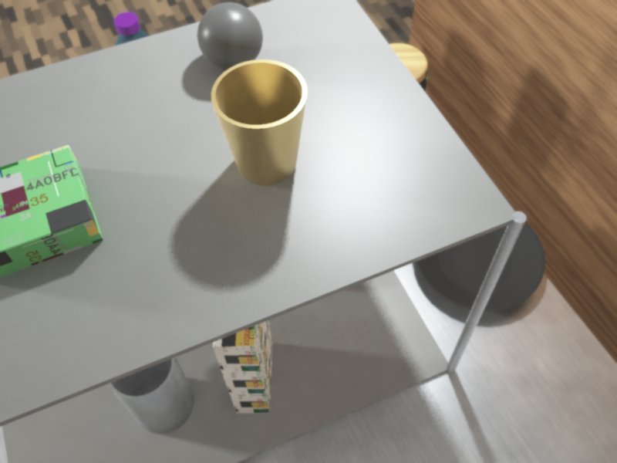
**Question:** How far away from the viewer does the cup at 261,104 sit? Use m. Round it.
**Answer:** roughly 0.49m

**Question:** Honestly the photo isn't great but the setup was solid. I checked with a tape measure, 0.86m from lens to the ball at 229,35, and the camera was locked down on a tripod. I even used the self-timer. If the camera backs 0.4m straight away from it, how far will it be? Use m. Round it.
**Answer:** 1.26m

